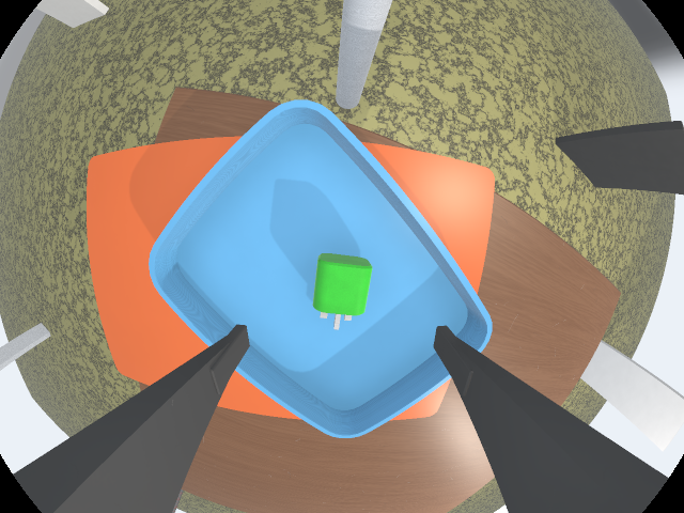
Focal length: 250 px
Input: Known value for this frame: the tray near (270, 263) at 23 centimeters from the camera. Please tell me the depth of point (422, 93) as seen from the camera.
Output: Depth: 85.9 centimeters.
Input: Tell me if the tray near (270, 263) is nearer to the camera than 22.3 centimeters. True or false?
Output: false
